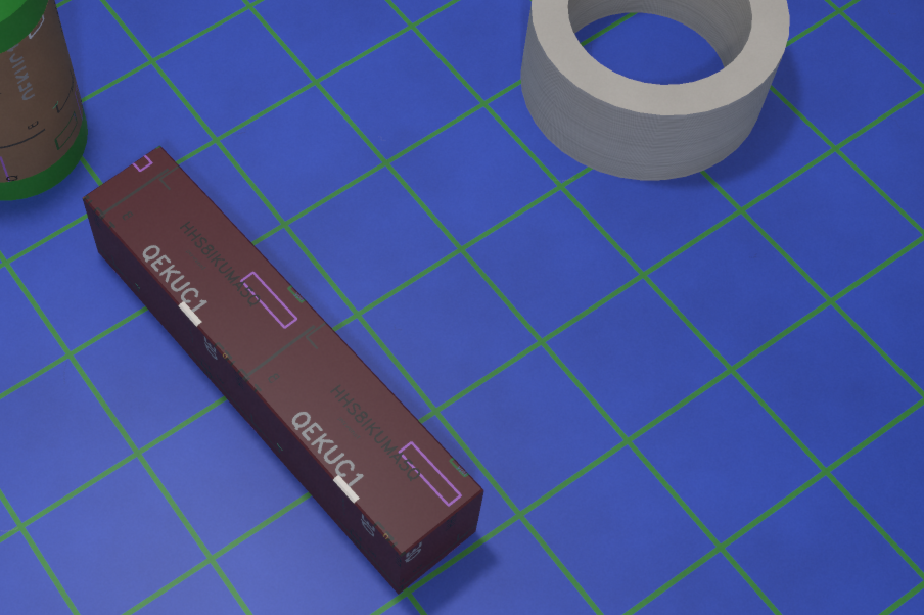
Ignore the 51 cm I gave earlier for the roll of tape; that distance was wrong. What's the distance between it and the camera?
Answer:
roughly 62.1 cm
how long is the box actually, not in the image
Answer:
roughly 19.9 cm
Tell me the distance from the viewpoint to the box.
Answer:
roughly 57.7 cm
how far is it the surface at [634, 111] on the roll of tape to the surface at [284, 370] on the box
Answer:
roughly 18 cm
